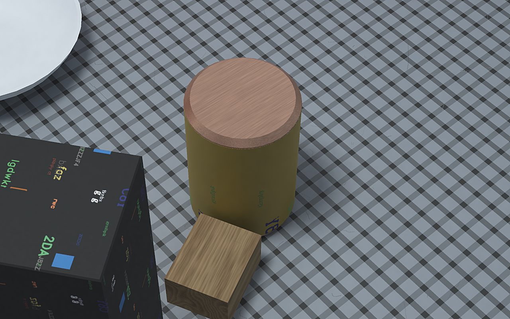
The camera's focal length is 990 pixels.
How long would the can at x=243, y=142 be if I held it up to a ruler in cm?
11.2 cm

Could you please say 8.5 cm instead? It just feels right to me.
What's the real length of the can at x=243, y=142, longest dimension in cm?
11.2 cm

